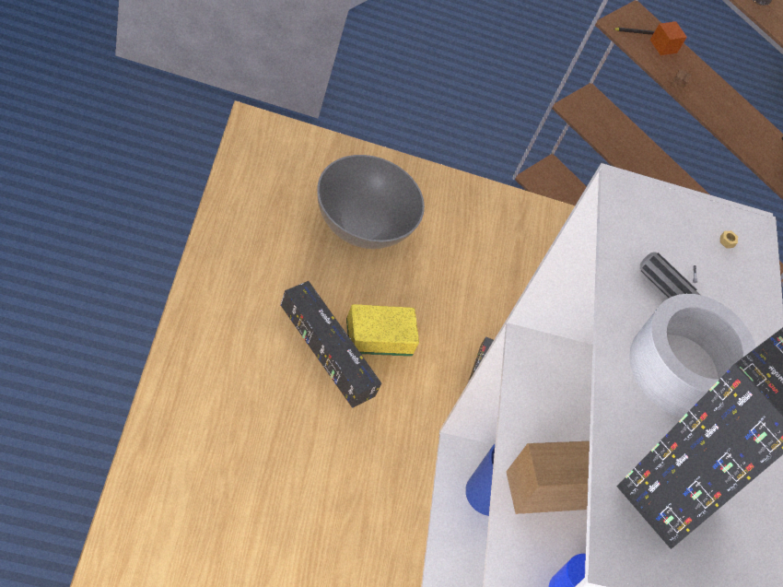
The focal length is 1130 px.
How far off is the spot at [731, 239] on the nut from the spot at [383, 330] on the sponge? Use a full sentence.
Taking depth into account, the spot at [383, 330] on the sponge and the spot at [731, 239] on the nut are 64.3 cm apart.
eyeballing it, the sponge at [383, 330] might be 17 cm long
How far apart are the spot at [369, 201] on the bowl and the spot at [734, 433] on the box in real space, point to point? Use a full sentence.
The direct distance between the spot at [369, 201] on the bowl and the spot at [734, 433] on the box works out to 110 cm.
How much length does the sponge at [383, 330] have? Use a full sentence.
Along its longest axis, the sponge at [383, 330] measures 10.4 cm.
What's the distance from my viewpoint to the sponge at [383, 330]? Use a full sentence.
The depth at the sponge at [383, 330] is 166.6 cm.
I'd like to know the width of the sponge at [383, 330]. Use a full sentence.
The sponge at [383, 330] has a width of 7.2 cm.
